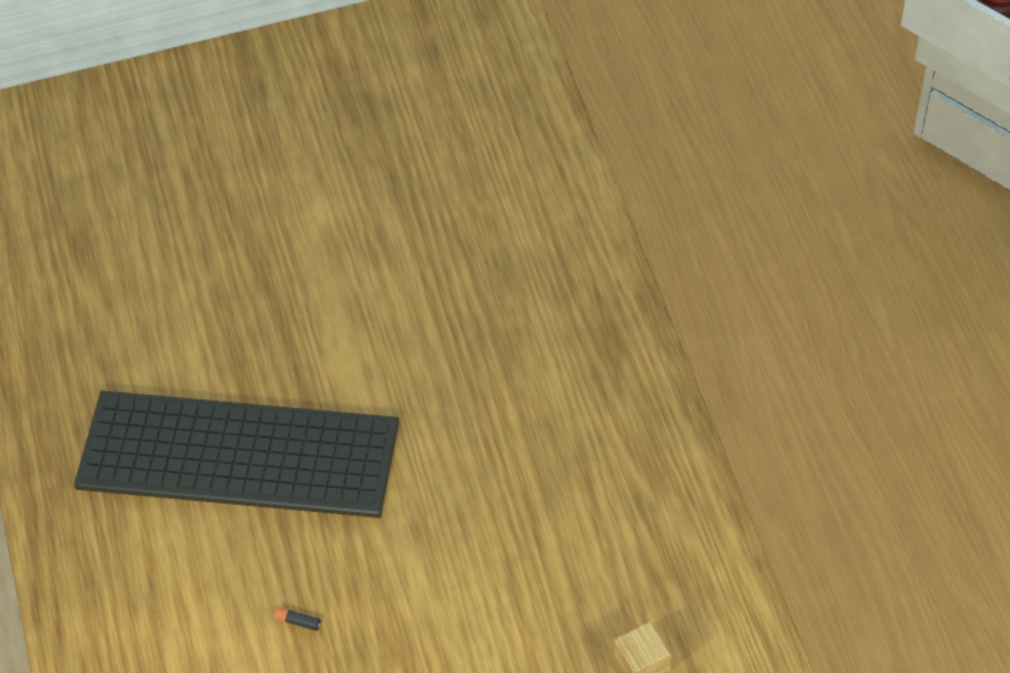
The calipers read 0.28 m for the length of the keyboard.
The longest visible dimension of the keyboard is 0.28 m.
